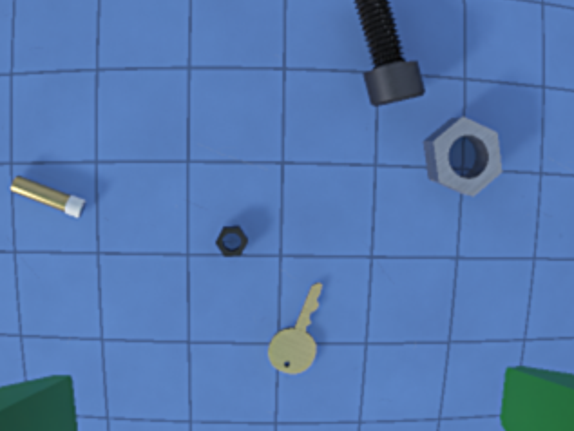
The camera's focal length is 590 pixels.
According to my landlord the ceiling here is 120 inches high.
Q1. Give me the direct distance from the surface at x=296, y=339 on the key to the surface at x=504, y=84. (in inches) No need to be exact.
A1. 8 inches.

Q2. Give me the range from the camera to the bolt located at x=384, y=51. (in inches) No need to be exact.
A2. 12 inches.

